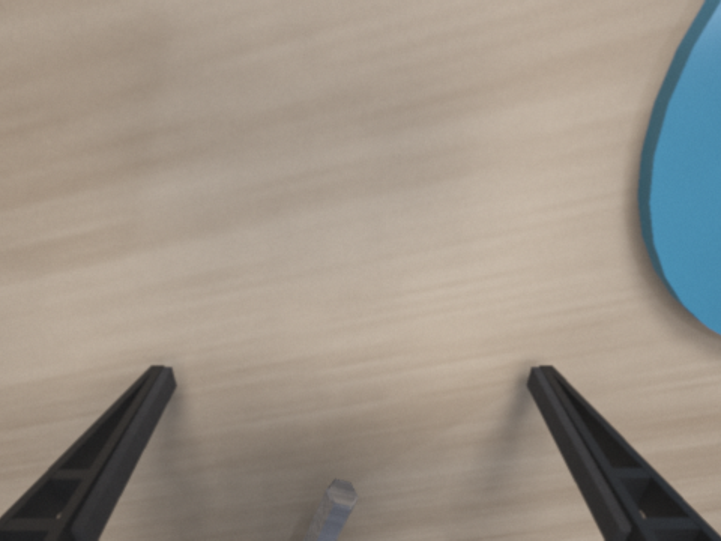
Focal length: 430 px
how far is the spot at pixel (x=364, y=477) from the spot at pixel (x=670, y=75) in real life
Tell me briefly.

I'd say 0.113 meters.

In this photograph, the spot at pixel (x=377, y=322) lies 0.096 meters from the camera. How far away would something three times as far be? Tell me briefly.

It works out to 0.288 meters.

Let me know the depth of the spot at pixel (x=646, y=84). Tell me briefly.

Depth: 0.074 meters.

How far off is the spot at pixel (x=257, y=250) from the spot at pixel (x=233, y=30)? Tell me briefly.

I get 0.04 meters.

